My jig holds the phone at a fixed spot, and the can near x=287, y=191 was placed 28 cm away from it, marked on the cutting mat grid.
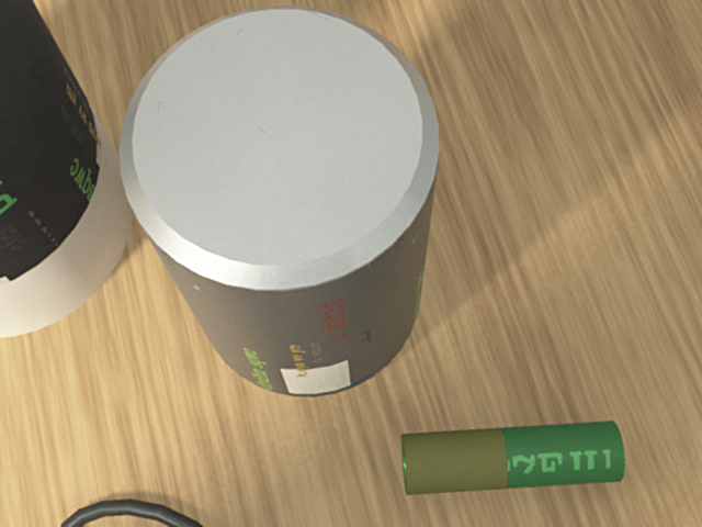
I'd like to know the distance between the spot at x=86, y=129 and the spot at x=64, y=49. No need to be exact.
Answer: 13 cm
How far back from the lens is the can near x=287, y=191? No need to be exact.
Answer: 28 cm
